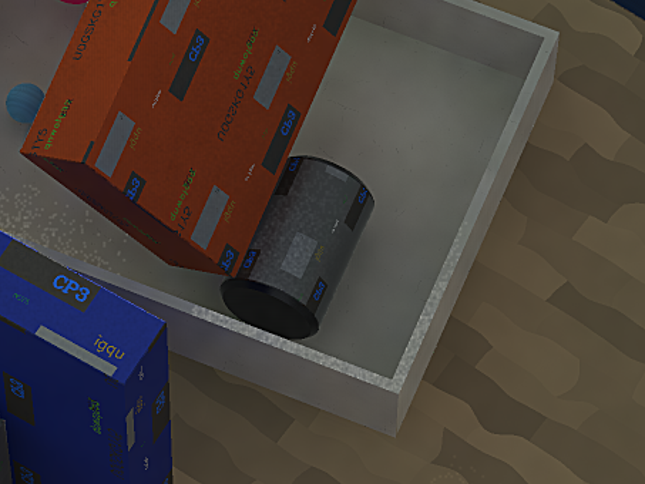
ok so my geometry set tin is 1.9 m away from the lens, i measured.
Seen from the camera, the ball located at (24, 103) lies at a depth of 3.3 m.
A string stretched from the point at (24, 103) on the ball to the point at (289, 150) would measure 0.2 m.
